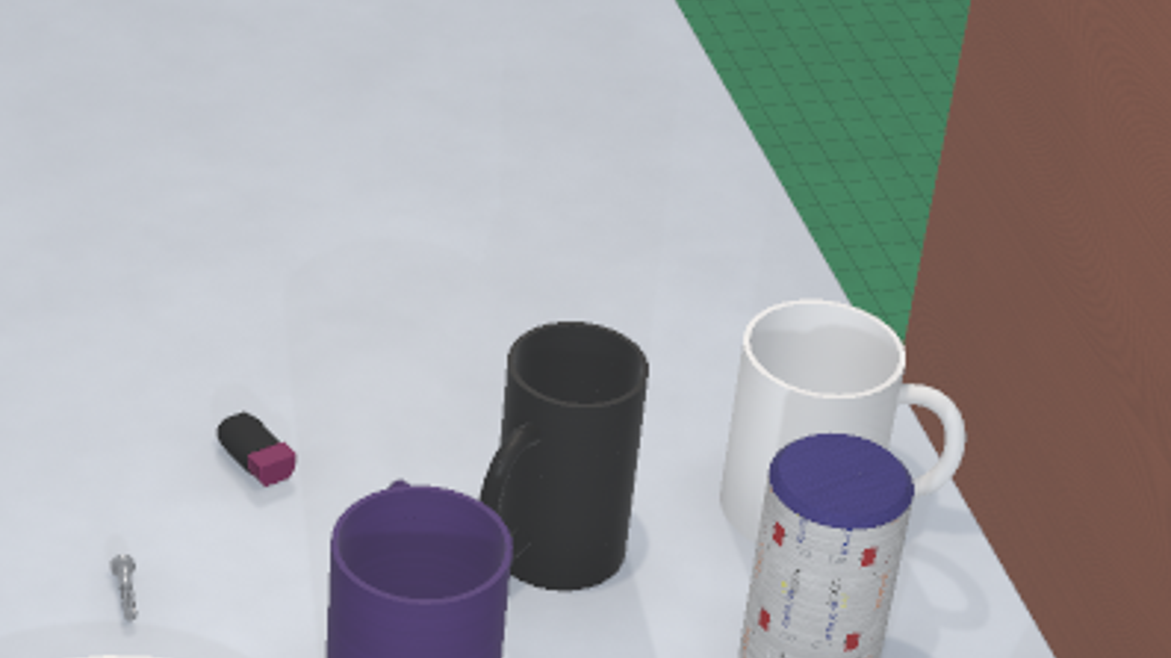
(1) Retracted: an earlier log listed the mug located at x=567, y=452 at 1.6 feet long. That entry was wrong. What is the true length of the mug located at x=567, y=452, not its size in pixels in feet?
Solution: 0.4 feet
